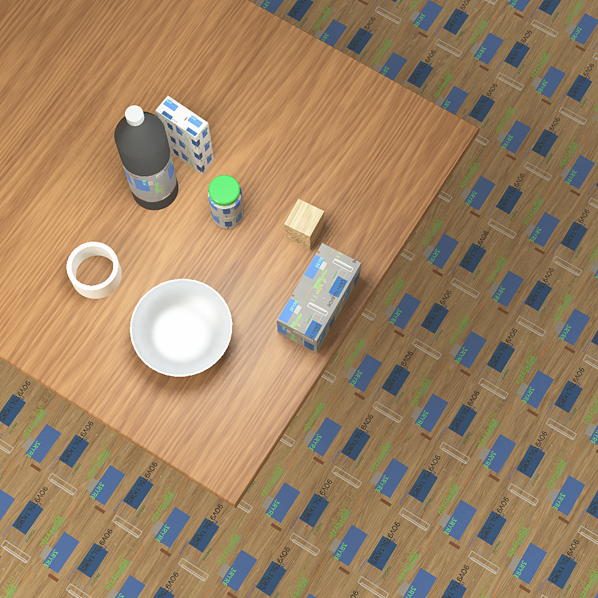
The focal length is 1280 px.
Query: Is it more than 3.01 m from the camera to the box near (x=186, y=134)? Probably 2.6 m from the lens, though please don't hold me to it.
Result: no
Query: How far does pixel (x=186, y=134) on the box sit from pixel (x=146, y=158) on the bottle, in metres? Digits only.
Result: 0.13
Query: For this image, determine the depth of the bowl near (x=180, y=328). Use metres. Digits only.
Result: 2.32
